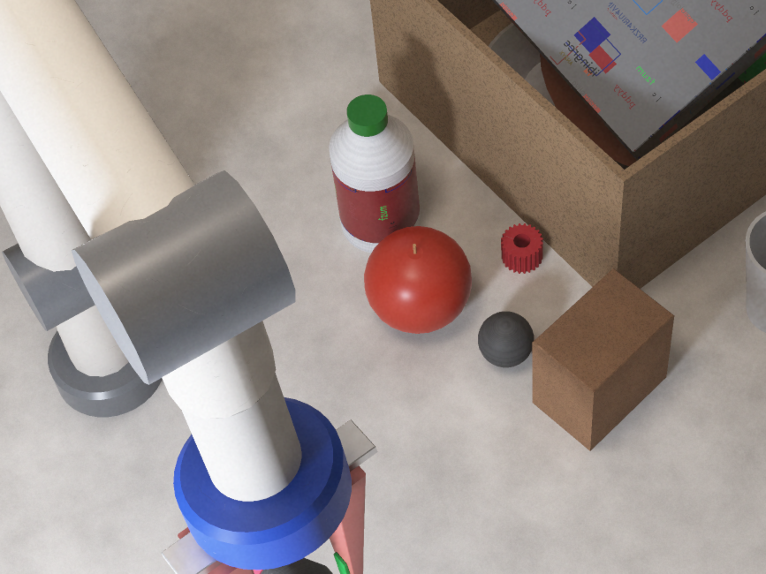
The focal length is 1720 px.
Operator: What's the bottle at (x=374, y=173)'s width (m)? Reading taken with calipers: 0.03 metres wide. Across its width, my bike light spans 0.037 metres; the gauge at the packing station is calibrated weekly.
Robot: 0.03 metres
